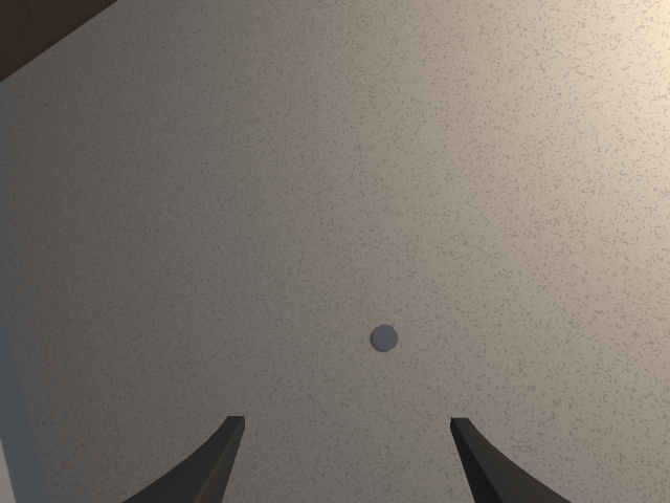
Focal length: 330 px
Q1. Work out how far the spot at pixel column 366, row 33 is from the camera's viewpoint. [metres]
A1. 0.351

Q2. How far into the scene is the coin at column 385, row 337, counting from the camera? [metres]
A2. 0.313

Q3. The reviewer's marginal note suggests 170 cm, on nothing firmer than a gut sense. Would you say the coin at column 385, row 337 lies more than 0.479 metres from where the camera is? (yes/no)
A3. No.

